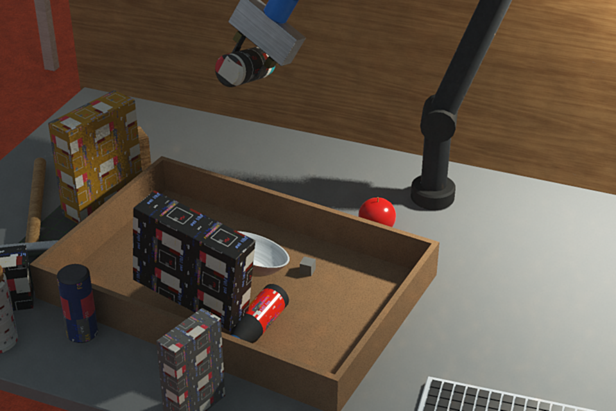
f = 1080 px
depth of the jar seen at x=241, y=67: 6.6 feet
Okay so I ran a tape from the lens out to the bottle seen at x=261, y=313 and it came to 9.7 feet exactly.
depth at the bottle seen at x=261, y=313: 9.7 feet
